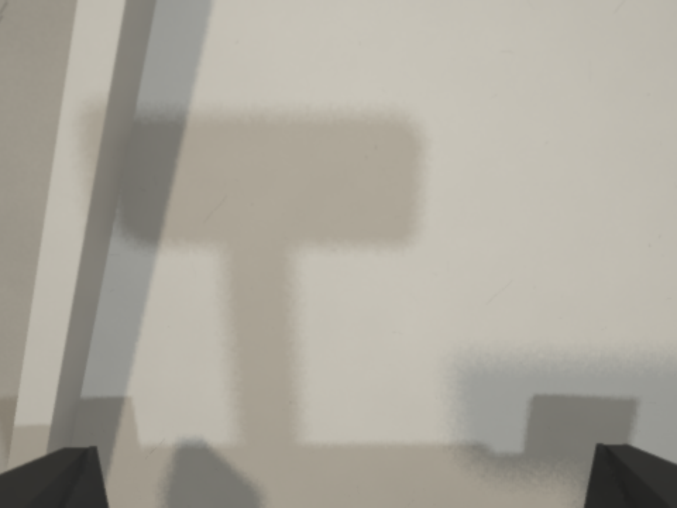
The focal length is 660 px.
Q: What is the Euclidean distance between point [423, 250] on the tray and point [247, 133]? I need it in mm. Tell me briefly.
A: roughly 47 mm
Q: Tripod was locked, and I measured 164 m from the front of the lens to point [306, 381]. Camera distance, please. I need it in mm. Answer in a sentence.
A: 164 m can't be right. It looks like about 164 mm.
